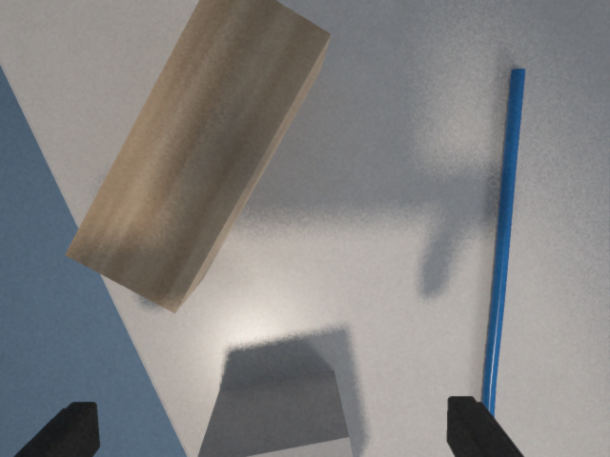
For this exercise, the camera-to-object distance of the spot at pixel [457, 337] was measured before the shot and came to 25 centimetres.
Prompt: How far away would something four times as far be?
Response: 100 centimetres

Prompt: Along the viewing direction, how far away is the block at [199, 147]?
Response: 17 centimetres

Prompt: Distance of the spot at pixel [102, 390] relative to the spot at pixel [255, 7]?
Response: 162 centimetres

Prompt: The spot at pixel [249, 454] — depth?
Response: 19 centimetres

